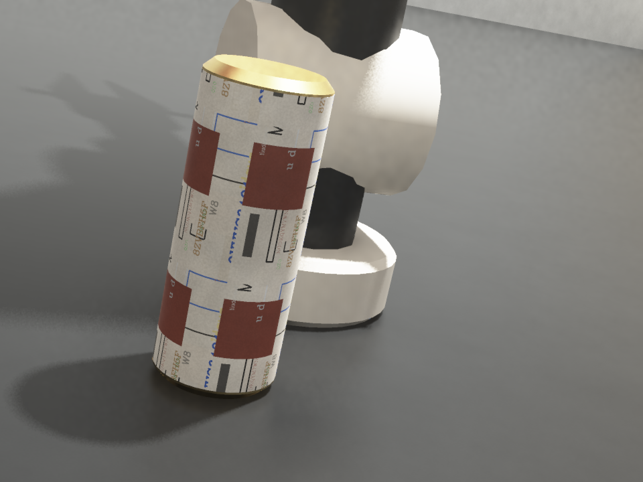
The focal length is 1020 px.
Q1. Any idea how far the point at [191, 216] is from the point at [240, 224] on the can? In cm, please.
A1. 2.2 centimeters

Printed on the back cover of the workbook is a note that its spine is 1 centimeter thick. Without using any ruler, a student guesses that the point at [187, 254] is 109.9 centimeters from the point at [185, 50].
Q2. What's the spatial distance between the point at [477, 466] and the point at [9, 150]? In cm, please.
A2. 44.8 centimeters

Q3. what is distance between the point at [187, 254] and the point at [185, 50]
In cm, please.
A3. 105.4 centimeters

